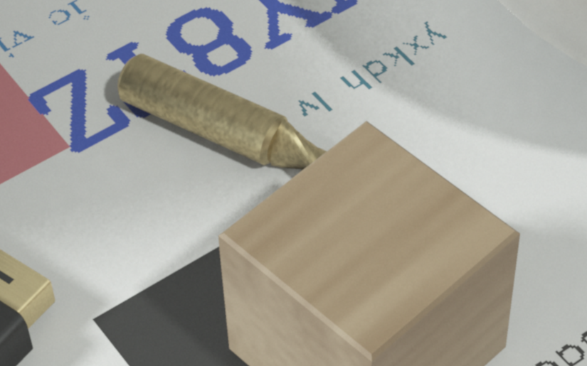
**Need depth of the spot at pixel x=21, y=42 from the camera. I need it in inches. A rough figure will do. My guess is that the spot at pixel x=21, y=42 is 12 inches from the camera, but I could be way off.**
14

